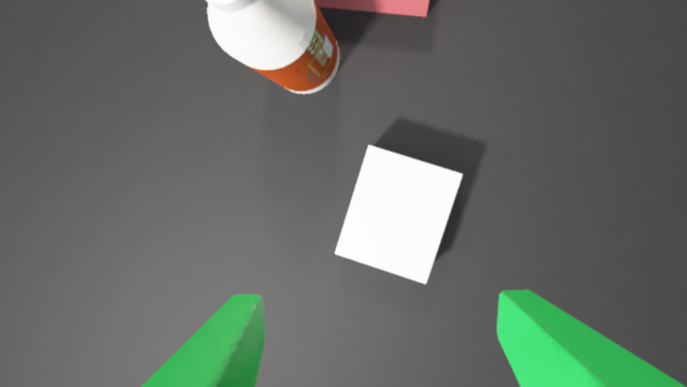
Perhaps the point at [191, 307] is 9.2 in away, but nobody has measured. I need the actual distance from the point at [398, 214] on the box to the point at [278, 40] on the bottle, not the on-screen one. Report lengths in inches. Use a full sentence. In the real scene, the point at [398, 214] on the box and the point at [278, 40] on the bottle are separated by 6.5 in, point to point.
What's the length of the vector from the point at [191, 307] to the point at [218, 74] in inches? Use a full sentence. The straight-line distance between the point at [191, 307] and the point at [218, 74] is 8.5 in.
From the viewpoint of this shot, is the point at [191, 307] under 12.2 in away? No.
